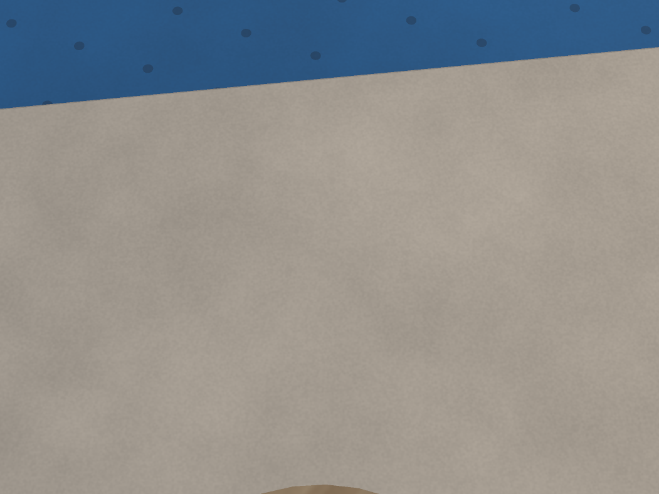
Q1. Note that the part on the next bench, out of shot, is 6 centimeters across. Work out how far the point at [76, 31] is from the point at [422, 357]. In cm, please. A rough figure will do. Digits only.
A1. 14

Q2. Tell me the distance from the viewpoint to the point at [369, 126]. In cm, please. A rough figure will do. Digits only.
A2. 39

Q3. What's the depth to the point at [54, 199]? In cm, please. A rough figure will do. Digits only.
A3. 38

